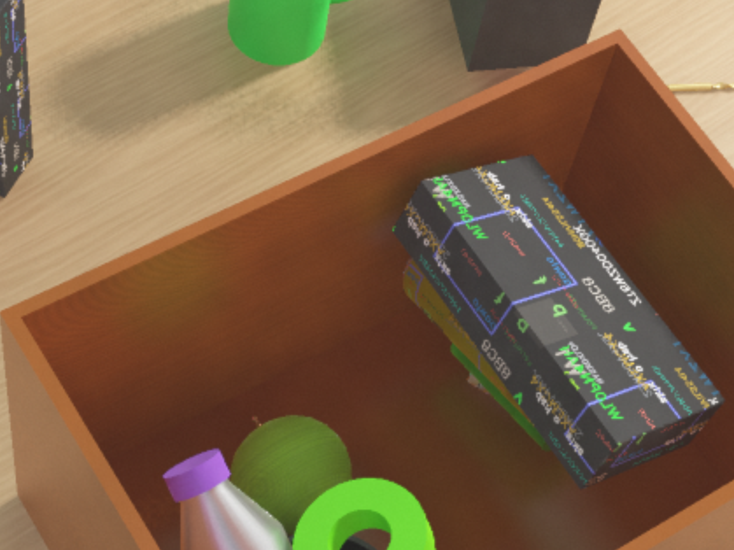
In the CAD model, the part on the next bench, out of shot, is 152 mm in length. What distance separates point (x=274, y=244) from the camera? ~1017 mm.
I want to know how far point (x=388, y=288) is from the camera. ~1156 mm.
